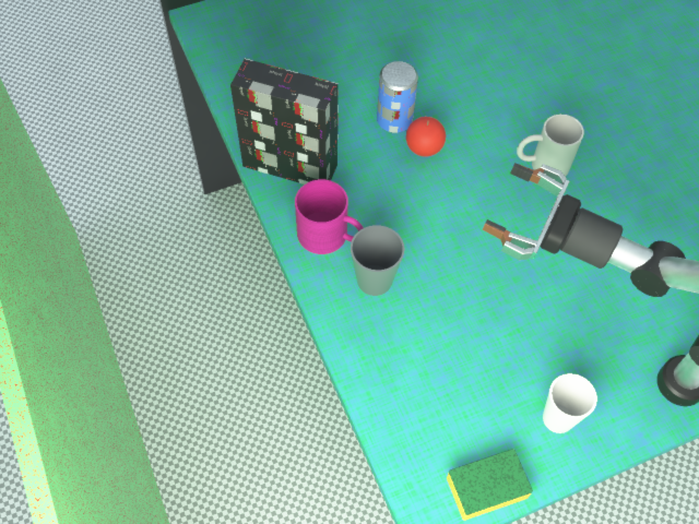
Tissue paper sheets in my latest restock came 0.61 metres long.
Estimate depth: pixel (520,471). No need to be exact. Its depth is about 1.2 metres.
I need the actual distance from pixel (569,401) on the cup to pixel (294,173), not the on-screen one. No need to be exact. I get 0.6 metres.
